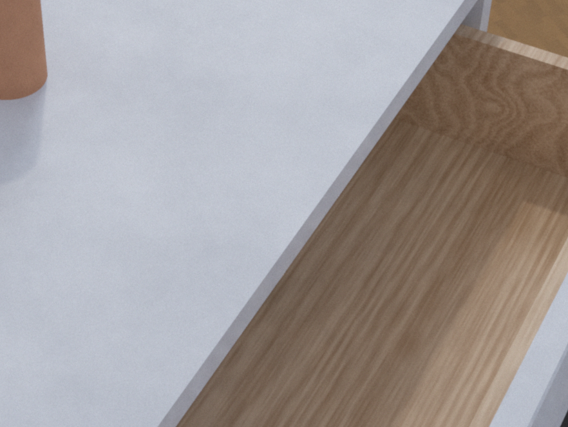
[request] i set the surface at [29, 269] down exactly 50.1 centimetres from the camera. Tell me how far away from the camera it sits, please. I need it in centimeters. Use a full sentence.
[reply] Seen from the camera, the surface at [29, 269] lies at a depth of 50.1 cm.
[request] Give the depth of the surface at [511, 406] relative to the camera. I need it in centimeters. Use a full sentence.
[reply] The z-distance from the camera to the surface at [511, 406] is 48.4 cm.
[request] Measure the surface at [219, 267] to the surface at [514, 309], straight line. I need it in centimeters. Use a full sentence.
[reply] Taking depth into account, the surface at [219, 267] and the surface at [514, 309] are 16 cm apart.
